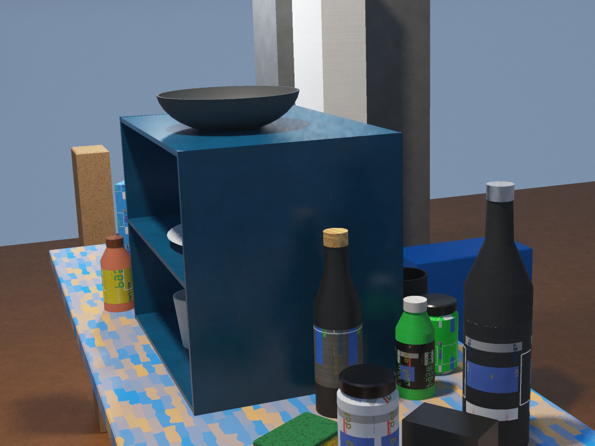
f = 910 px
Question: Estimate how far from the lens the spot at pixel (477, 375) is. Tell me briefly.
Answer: 101.7 centimeters or so.

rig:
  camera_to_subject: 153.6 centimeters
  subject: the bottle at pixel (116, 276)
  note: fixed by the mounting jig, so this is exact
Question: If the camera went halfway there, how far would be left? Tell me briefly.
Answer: That comes to 76.8 centimeters.

